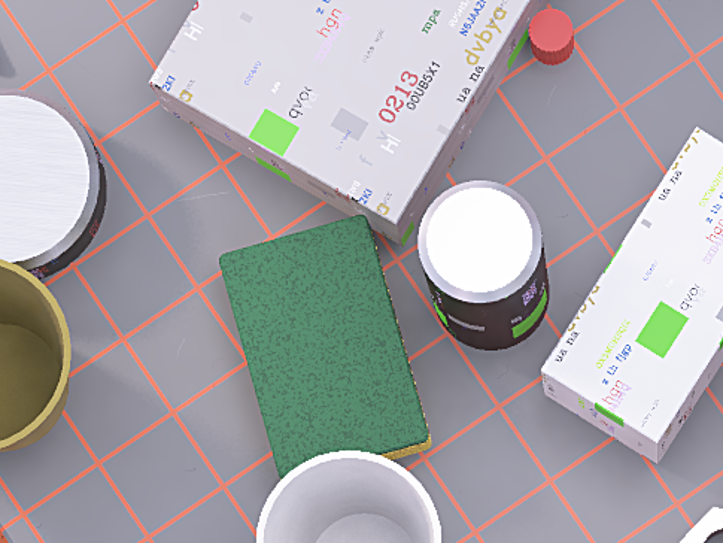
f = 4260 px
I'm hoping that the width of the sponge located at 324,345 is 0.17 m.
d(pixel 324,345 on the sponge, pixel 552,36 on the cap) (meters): 0.17
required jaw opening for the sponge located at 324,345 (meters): 0.07
